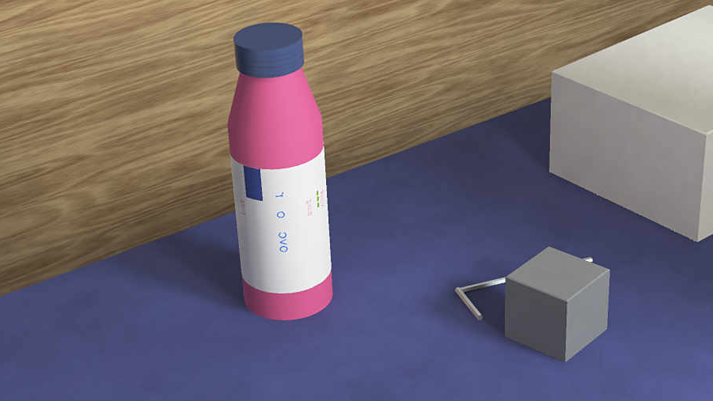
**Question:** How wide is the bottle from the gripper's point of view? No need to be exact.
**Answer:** 0.04 m.

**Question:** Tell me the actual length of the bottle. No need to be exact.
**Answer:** 0.14 m.

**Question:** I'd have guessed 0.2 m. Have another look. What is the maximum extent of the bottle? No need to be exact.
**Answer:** 0.14 m.

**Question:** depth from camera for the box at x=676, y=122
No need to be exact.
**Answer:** 0.73 m.

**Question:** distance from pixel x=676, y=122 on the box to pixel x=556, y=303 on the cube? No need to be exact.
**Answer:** 0.13 m.

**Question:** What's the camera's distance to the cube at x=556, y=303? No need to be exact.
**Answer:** 0.66 m.

